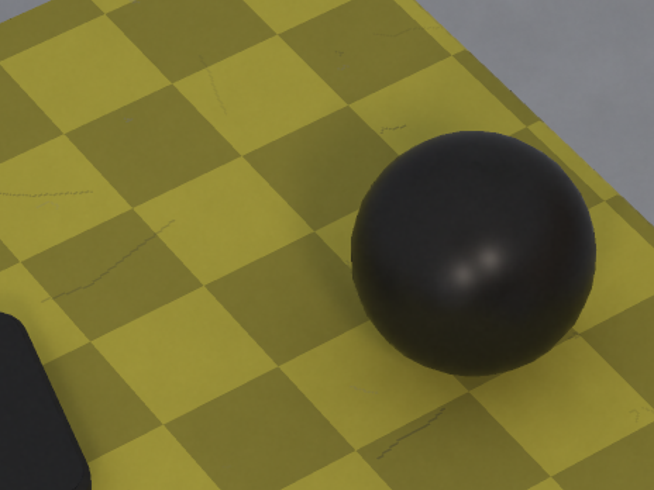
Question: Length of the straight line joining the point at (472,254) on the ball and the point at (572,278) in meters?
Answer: About 0.031 m.

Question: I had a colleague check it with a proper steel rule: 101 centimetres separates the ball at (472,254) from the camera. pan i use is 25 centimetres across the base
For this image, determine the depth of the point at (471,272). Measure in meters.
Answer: About 1.01 m.

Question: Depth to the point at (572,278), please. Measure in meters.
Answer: About 1.024 m.

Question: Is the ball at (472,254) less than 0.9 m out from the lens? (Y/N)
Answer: N.

